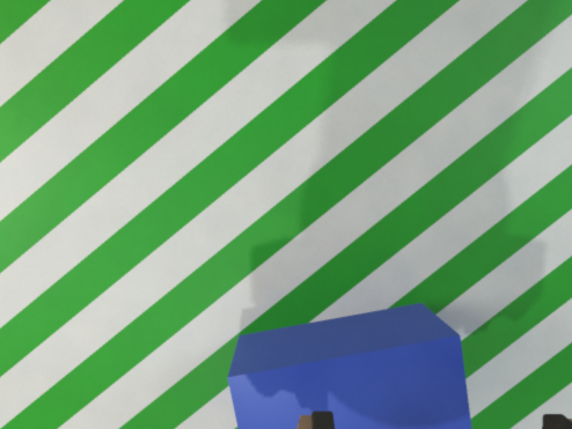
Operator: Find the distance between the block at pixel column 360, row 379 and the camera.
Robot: 155 mm
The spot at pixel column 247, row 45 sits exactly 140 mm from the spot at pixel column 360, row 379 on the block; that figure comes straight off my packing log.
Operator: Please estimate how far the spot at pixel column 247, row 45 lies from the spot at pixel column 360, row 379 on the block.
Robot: 140 mm
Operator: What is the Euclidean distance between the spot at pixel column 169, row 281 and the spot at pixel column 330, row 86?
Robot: 109 mm
